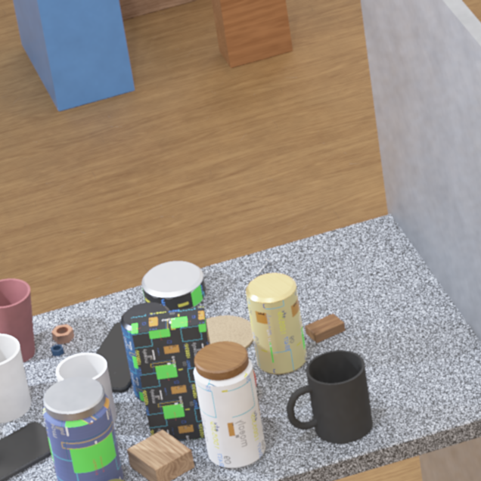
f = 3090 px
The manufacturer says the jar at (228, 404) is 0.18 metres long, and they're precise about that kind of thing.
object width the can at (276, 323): 0.07 metres.
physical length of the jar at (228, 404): 0.18 metres.
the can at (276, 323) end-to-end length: 0.15 metres.
